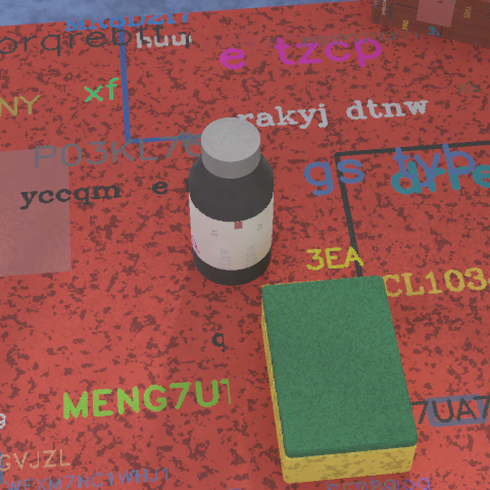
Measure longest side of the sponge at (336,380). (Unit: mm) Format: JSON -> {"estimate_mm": 103}
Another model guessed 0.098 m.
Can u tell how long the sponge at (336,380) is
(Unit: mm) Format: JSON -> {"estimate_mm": 103}
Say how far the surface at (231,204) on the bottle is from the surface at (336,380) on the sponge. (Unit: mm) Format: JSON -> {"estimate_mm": 104}
